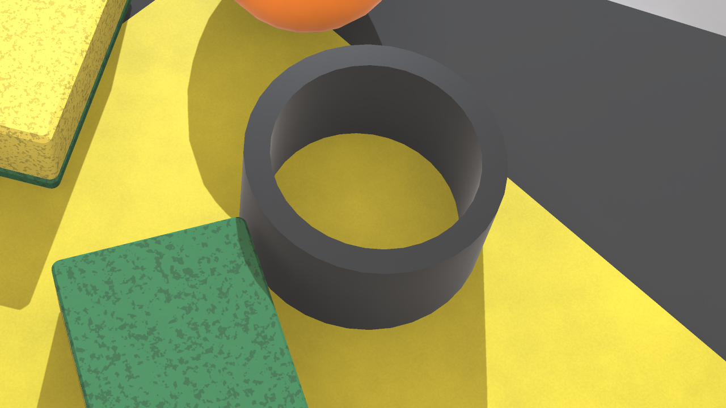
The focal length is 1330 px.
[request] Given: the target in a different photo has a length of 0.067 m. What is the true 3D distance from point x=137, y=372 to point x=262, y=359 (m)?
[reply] 0.041 m.
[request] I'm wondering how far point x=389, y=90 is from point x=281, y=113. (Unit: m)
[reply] 0.048 m.
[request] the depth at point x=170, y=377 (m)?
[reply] 0.437 m.
